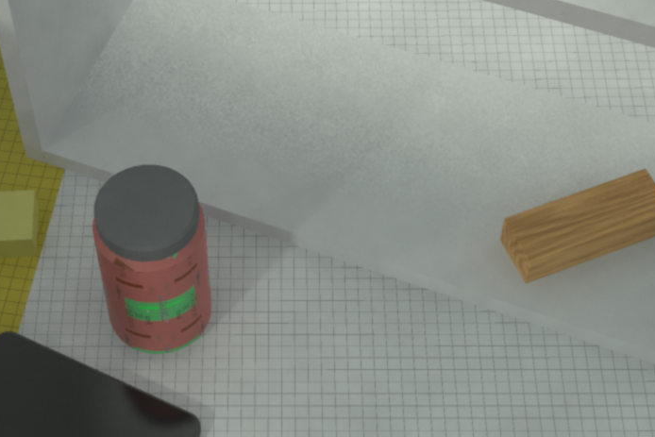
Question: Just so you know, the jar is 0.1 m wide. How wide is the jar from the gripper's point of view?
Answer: 0.1 m

